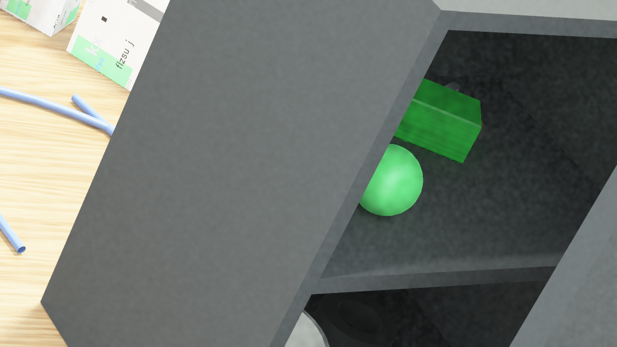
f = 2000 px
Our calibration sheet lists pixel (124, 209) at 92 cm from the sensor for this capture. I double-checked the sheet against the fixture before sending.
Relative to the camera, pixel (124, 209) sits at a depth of 92 cm.
